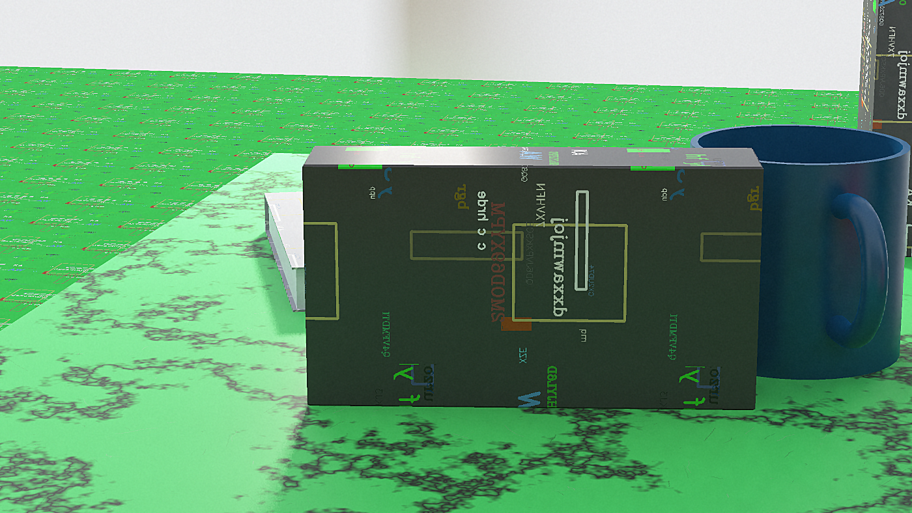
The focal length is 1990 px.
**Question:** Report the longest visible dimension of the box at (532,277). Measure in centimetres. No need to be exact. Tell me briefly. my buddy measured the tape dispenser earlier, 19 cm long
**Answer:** Looks like 17 cm.

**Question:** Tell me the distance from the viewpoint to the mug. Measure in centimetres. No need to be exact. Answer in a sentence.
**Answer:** The mug sits about 79 cm away.

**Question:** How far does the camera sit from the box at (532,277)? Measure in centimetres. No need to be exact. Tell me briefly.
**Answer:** Roughly 75 cm from the viewpoint.

